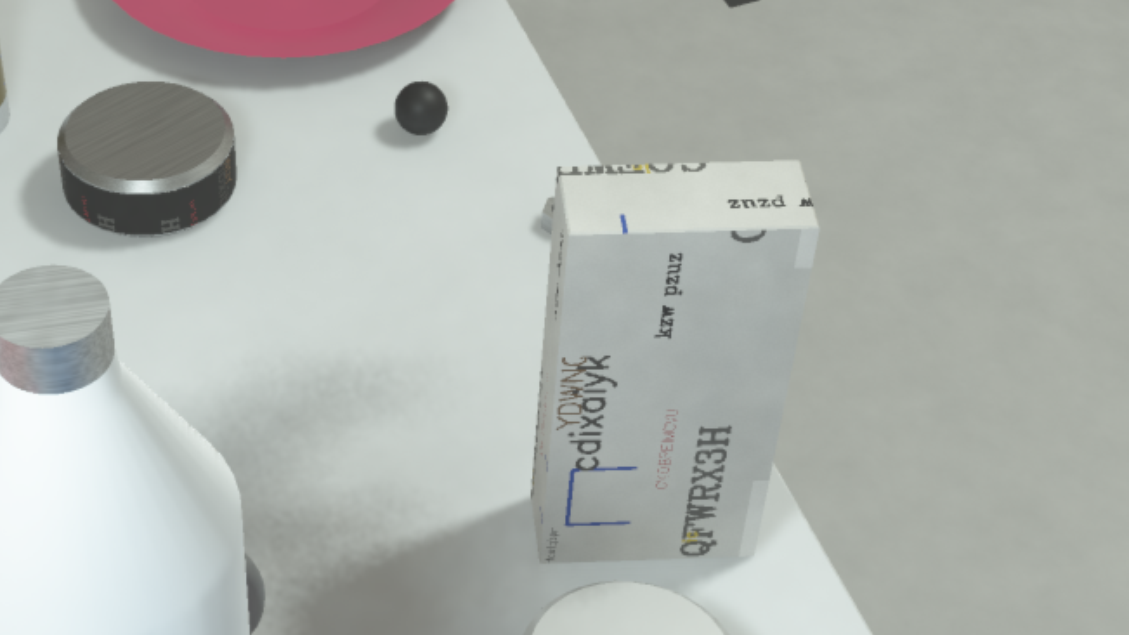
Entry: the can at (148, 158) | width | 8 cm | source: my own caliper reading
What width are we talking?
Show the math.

Physical size = 8.0 cm, as given
No estimate is needed, so the answer is 8.0 cm.
